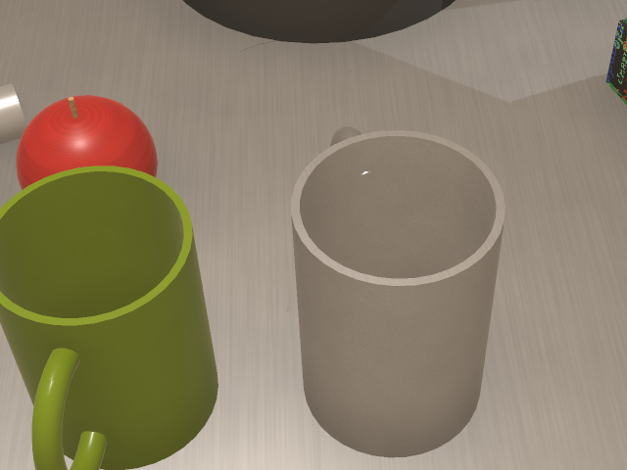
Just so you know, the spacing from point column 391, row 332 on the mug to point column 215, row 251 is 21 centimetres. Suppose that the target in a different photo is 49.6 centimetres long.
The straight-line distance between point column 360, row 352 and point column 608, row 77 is 35.3 centimetres.
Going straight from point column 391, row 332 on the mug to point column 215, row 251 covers 21 centimetres.
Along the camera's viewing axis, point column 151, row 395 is 55.1 centimetres out.
